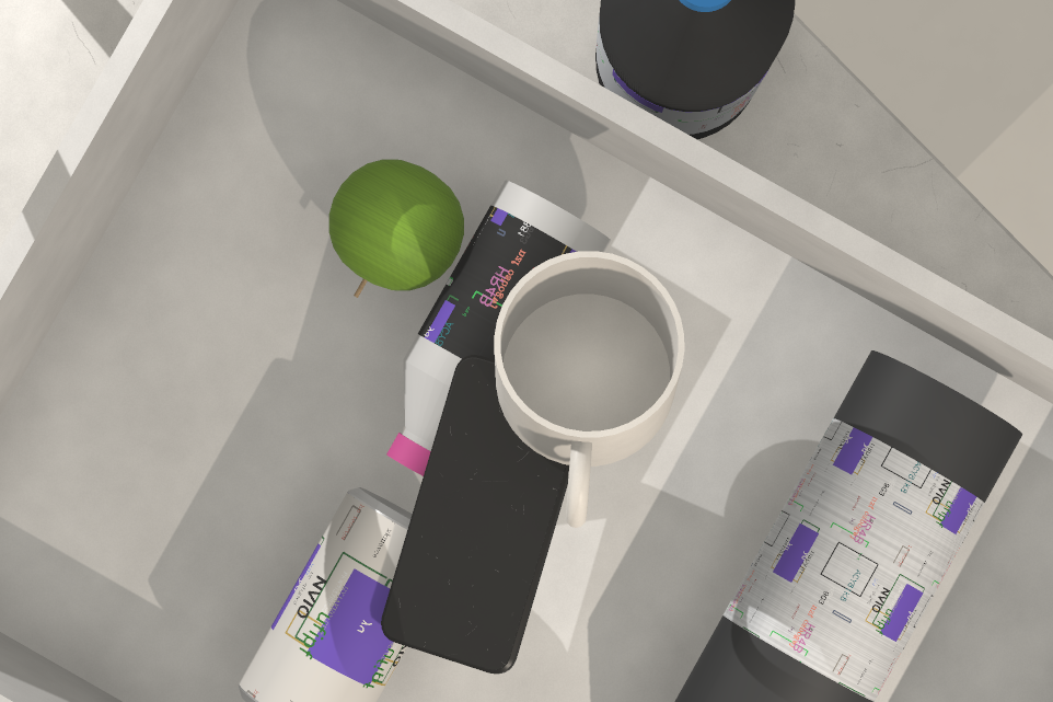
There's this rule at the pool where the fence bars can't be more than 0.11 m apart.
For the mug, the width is 0.09 m.
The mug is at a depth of 1.5 m.
